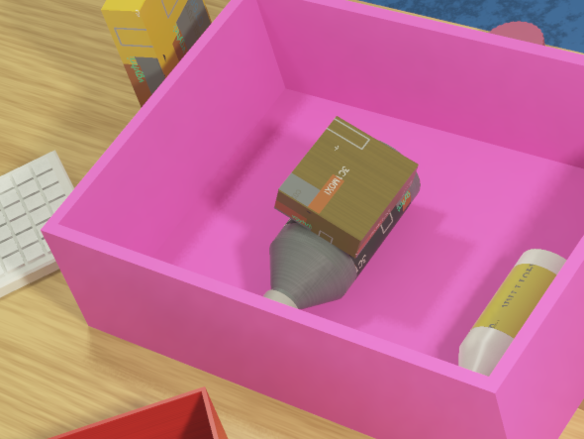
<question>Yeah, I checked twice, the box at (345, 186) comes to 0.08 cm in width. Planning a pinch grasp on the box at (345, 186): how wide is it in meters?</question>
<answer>That 0.08 cm doesn't fit this picture. I'd estimate 0.08 m.</answer>
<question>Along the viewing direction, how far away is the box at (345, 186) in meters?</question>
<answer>roughly 1.39 m</answer>
